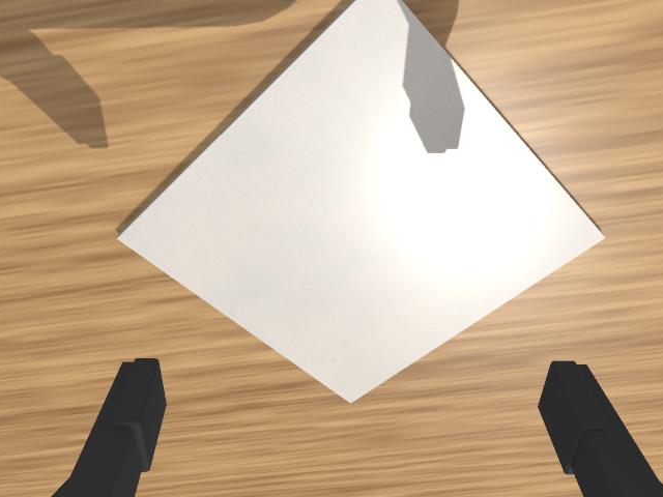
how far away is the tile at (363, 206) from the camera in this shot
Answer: roughly 183 millimeters
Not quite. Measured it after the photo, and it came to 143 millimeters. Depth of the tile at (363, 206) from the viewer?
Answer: 143 millimeters
